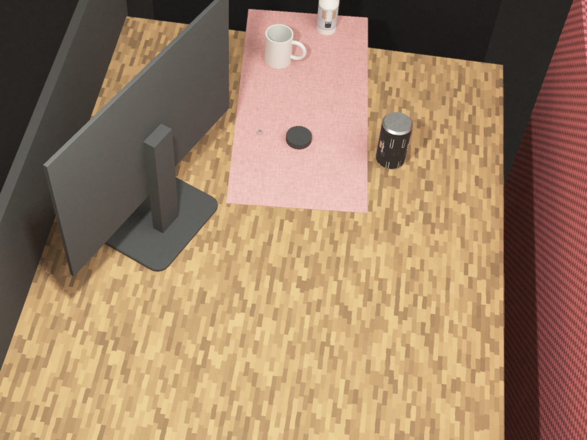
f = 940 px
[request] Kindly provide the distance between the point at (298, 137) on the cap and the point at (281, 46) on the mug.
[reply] Approximately 24 cm.
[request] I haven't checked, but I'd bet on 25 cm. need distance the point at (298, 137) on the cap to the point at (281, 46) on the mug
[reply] Approximately 24 cm.
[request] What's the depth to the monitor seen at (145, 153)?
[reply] Approximately 176 cm.
